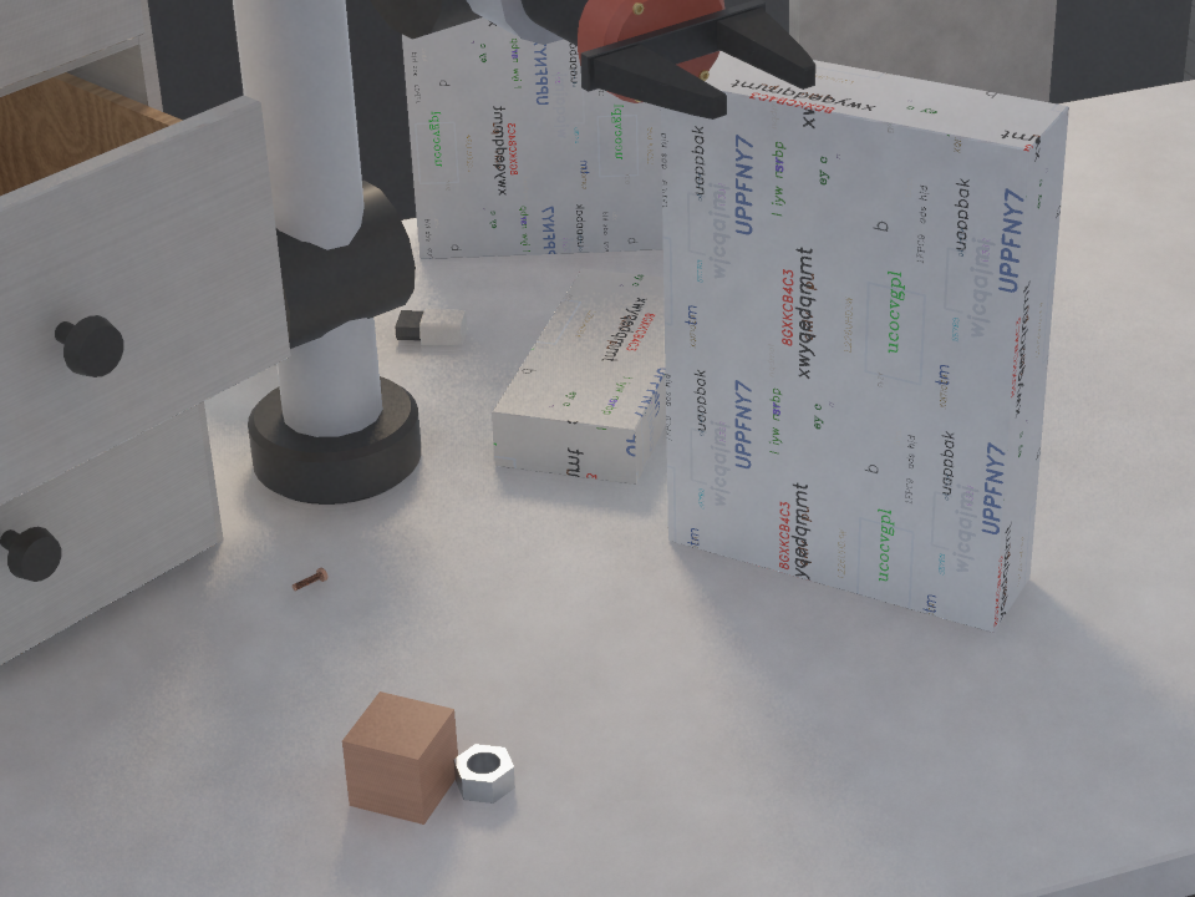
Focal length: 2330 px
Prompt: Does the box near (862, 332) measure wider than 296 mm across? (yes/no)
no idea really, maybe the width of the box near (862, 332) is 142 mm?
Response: No.

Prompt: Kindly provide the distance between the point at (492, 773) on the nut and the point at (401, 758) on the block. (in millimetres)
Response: 50 mm.

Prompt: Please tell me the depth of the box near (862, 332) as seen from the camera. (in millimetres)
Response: 1158 mm.

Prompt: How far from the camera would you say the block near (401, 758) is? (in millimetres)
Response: 1081 mm.

